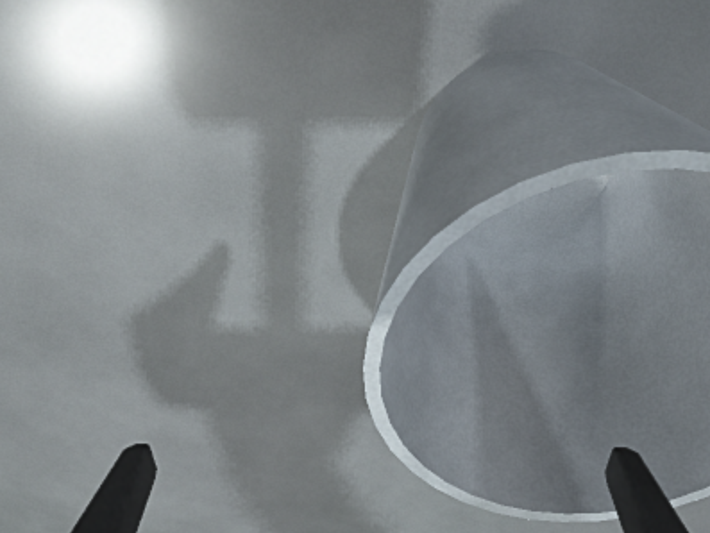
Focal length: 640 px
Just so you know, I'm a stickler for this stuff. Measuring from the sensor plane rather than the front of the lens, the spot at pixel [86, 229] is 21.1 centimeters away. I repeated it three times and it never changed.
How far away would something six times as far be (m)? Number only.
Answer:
1.266
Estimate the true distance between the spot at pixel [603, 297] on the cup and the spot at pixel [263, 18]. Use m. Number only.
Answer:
0.119
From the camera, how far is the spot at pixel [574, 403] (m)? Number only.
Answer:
0.157
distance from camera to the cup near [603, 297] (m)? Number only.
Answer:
0.174
